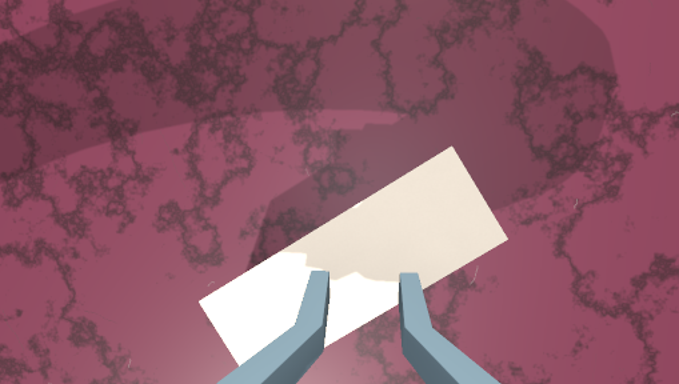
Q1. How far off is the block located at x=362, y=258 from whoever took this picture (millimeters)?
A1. Somewhere near 162 millimeters.

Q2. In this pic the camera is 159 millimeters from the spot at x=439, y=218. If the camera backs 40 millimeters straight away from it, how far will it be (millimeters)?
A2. It works out to 199 millimeters.

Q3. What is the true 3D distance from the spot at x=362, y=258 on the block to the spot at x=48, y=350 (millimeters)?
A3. I get 185 millimeters.

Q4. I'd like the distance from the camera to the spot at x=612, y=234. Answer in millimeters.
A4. 205 millimeters from the camera.

